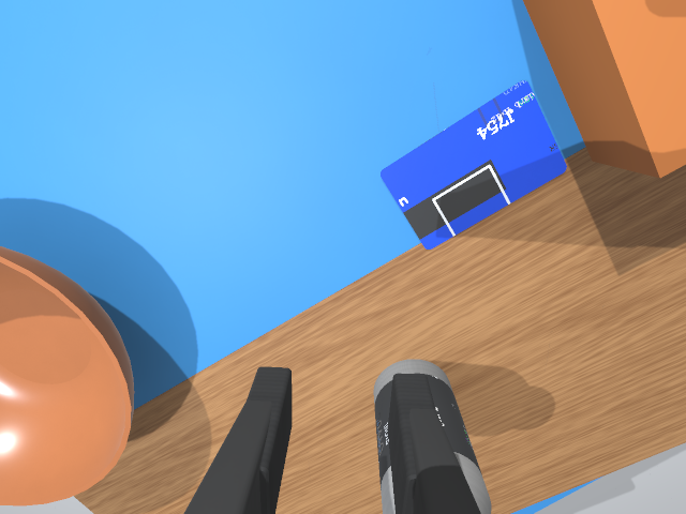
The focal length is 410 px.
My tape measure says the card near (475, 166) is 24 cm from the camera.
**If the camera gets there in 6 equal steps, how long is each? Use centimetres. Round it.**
4

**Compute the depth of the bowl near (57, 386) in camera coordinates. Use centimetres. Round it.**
30

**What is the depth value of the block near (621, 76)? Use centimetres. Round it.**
17

